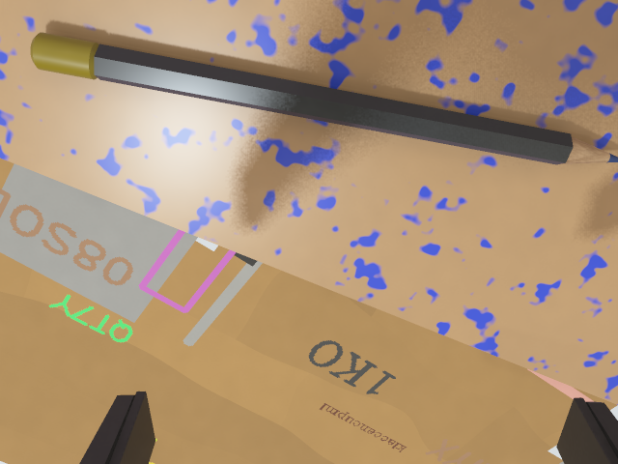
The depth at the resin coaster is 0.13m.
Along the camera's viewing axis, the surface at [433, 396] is 0.185m out.
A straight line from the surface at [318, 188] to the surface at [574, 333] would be 0.096m long.
